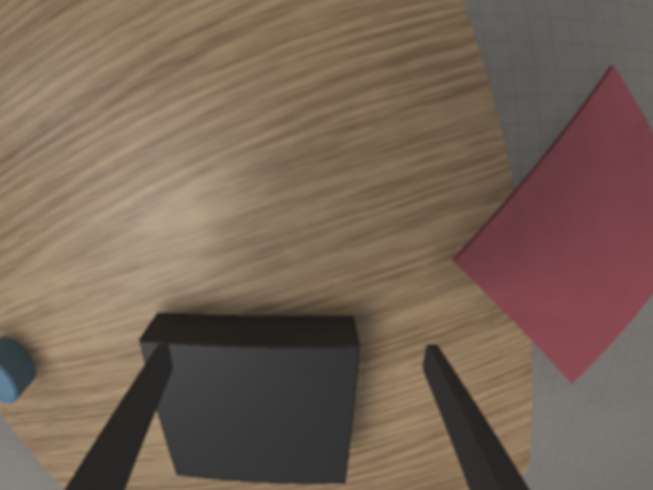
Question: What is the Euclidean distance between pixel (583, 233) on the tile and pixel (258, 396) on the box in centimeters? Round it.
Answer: 14cm

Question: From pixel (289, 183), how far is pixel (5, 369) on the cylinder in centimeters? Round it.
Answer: 15cm

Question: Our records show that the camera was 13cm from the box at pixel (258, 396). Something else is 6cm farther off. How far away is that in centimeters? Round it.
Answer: 19cm

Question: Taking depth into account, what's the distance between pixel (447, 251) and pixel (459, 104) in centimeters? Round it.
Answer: 5cm

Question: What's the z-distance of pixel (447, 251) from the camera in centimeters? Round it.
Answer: 14cm

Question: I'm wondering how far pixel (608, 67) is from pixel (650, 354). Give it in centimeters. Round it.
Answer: 15cm

